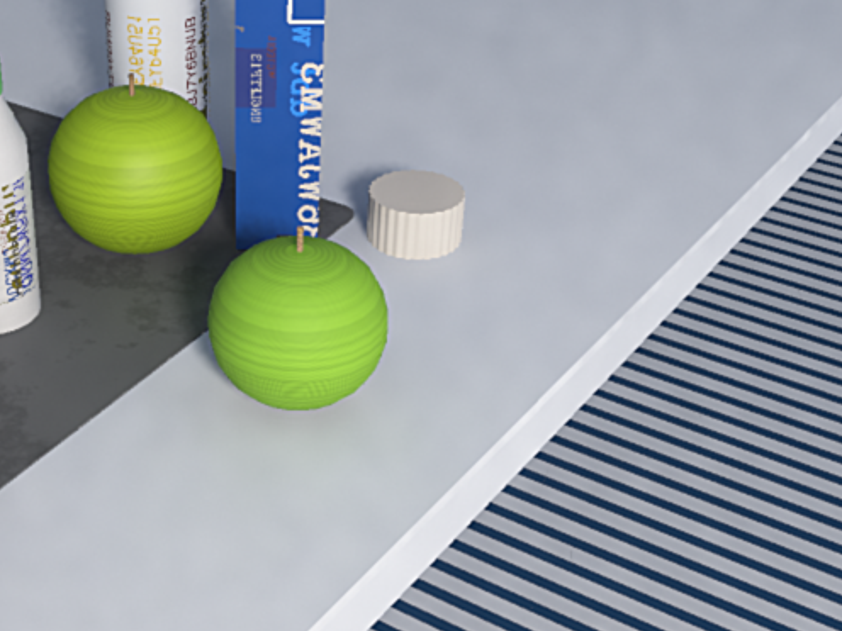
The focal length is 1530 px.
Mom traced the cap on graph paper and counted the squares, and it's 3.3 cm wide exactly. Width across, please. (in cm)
3.3 cm
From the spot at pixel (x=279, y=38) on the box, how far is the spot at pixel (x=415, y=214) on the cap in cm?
7.9 cm
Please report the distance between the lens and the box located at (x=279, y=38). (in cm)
49.8 cm
